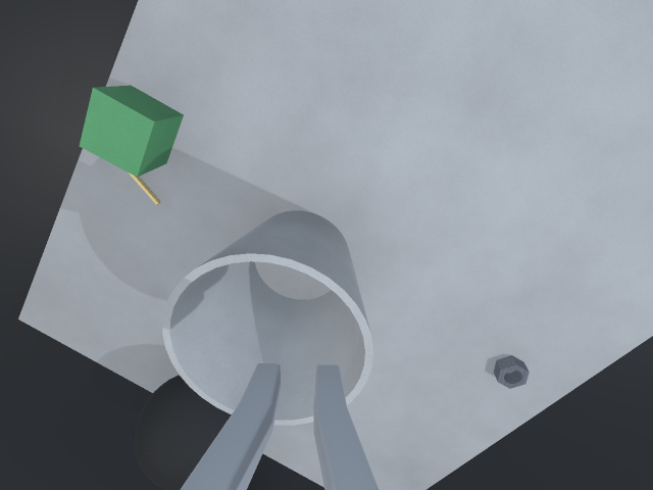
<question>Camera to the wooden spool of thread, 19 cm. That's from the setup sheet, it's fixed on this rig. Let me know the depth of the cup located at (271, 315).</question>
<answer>20.2 cm</answer>
